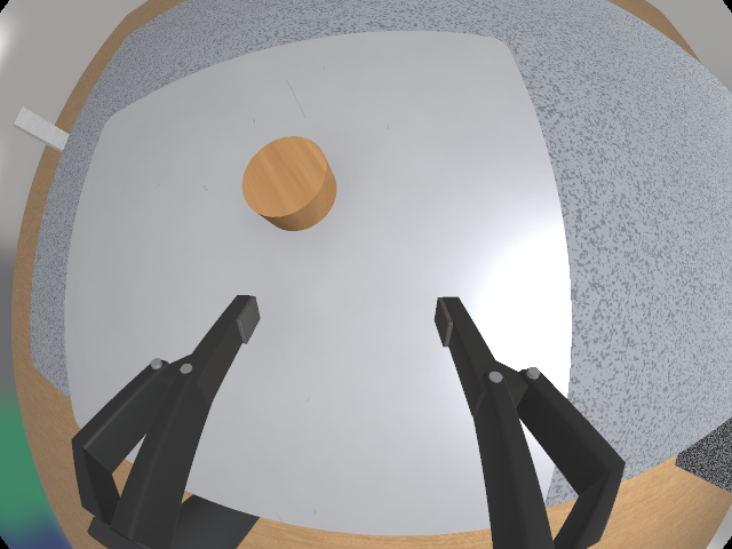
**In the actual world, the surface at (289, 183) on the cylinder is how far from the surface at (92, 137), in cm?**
35.8

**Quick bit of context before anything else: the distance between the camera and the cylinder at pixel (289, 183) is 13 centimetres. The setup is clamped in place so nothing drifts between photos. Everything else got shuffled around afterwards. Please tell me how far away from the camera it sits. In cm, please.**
13

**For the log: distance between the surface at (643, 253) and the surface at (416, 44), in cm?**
23.2

